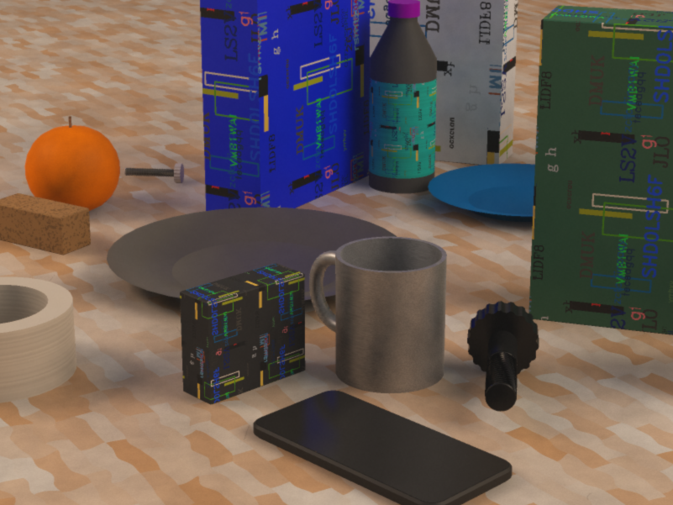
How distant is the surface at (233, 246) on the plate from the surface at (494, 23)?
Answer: ~38.6 centimeters
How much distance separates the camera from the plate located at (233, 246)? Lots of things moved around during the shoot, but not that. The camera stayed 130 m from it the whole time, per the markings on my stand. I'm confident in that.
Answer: About 125.3 centimeters, going by the photo. Is 130 m a typo?
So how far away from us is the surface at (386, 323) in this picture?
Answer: ~96.4 centimeters
